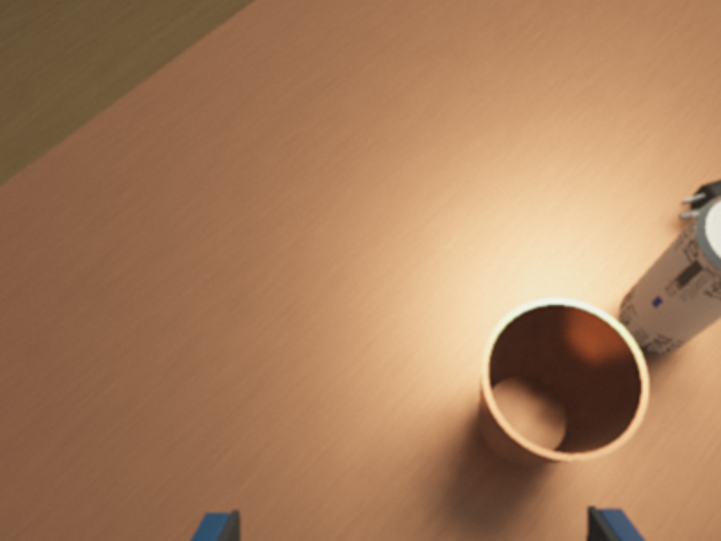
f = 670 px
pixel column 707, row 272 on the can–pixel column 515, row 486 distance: 0.18 metres
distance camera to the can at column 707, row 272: 0.352 metres
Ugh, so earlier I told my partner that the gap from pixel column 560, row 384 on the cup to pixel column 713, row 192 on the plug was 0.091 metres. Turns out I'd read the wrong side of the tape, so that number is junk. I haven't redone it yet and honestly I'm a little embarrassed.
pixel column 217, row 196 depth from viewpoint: 0.52 metres
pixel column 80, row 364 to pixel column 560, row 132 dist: 0.404 metres
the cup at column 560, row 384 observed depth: 0.435 metres
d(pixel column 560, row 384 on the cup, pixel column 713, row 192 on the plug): 0.185 metres
